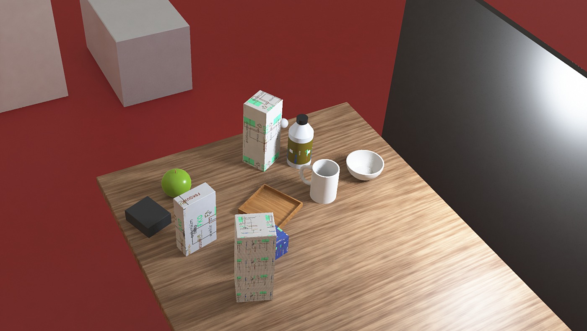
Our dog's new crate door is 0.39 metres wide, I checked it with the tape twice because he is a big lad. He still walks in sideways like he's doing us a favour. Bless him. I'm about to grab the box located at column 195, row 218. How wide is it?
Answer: 0.1 metres
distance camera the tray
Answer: 1.77 metres
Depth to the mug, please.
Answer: 1.73 metres
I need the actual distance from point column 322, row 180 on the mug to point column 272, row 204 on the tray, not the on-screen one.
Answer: 0.14 metres
